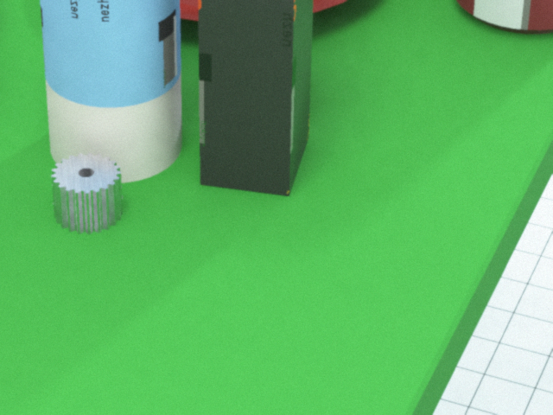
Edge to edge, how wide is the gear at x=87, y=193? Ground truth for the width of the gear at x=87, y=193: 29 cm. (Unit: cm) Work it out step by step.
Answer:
29 cm can't be right, so I'll go by the picture.
Depth ≈ 79.3 cm
Edges: (52, 195), (121, 191)
Apparent size = √((121 - 52)² + (195 - 191)²) = 69 px
Focal length ≈ 1870 px
Physical size = depth × apparent size / focal length = 79.3 × 69 / 1870 = 2.9 cm
